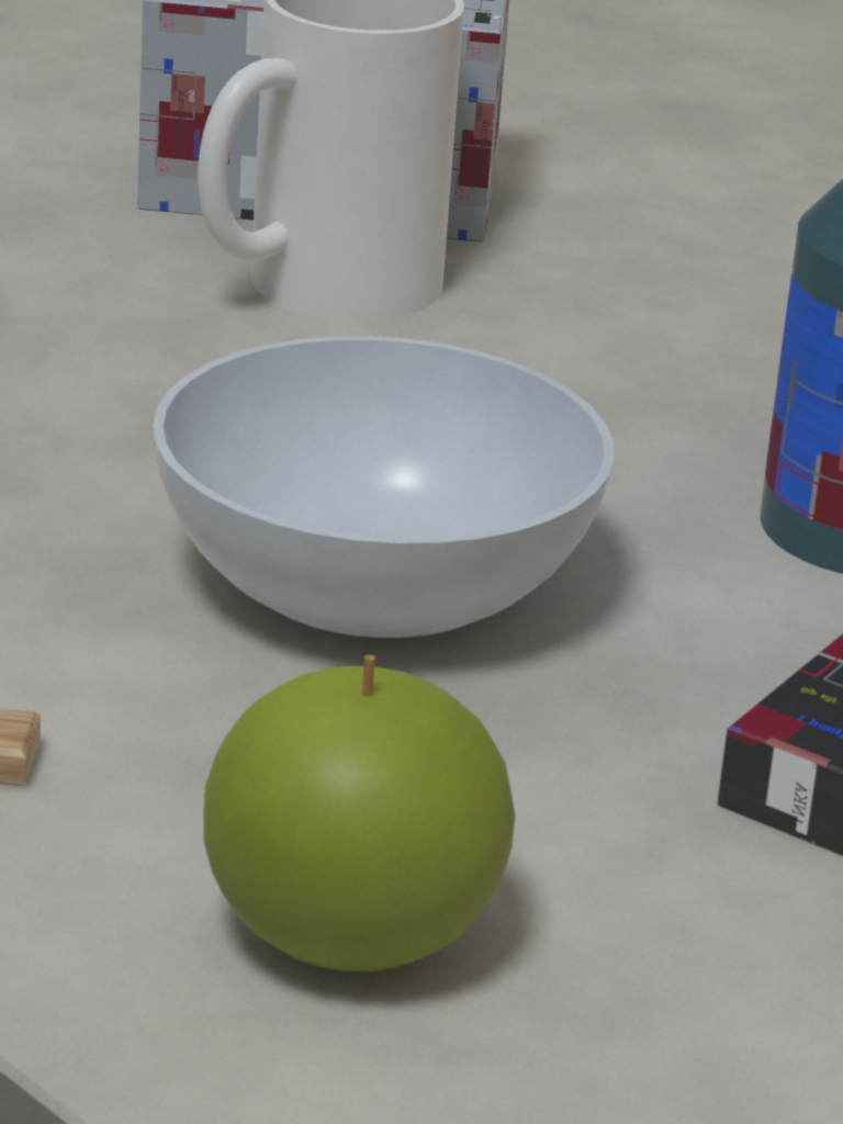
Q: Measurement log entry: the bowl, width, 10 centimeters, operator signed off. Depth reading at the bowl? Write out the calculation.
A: Real size = 10.0 cm (from the question)
Edge pixels: (165, 486), (606, 486)
Size in pixels = 606 − 165 = 441 px
Focal length ≈ 3250 px
Depth = focal length × real size ÷ size in pixels = 3250 × 10.0 ÷ 441 = 73.7 cm
